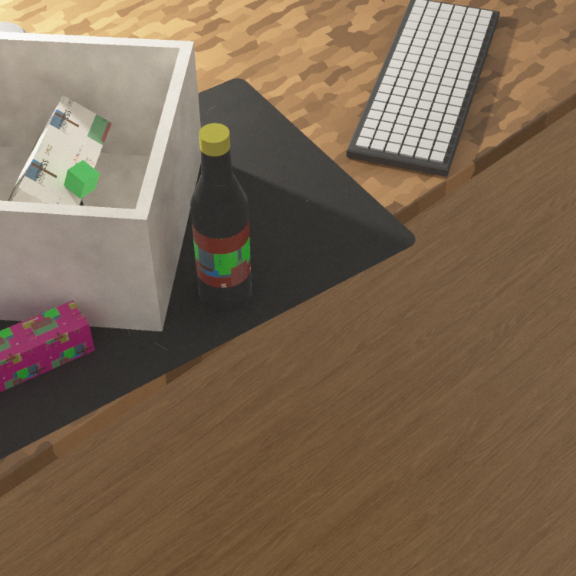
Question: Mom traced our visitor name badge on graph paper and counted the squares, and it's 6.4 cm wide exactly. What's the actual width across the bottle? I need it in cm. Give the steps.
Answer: Depth ≈ 115.0 cm
Edge pixels: (192, 219), (248, 215)
Size in pixels = √((248 − 192)² + (219 − 215)²) = 56 px
Focal length ≈ 1110 px
Physical size = depth × size in pixels / focal length = 115.0 × 56 / 1110 = 5.8 cm
